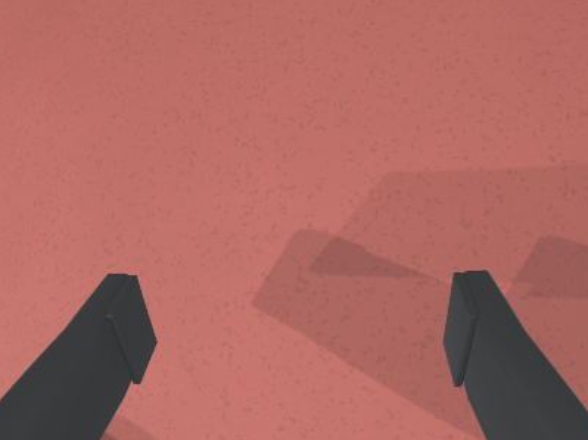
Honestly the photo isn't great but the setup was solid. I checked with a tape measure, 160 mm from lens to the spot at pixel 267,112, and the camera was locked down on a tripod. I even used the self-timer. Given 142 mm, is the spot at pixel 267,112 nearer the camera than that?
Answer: Nope.
